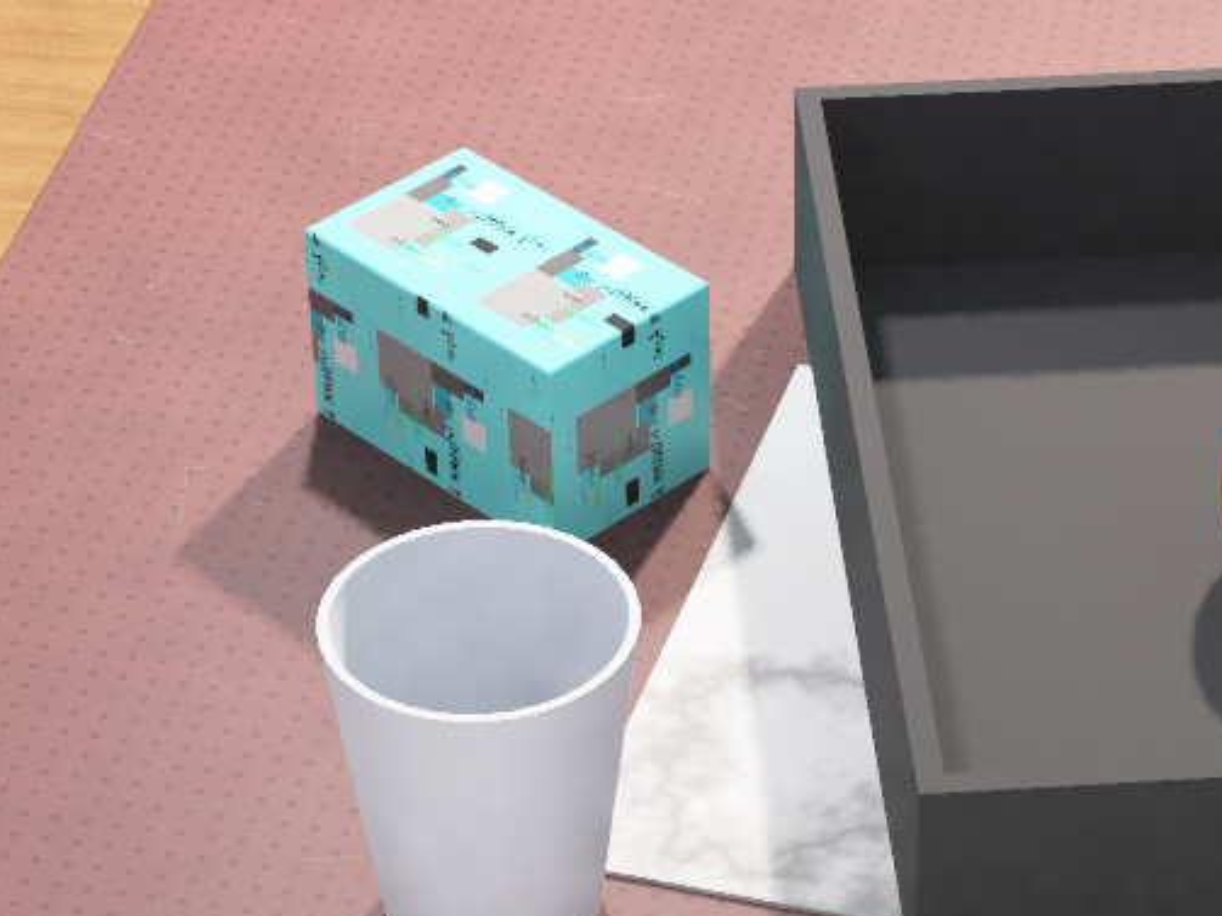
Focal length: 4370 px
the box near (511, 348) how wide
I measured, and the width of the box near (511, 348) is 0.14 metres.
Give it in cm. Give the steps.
Actual size ≈ 14.0 cm (from the question)
Answer: 14.0 cm
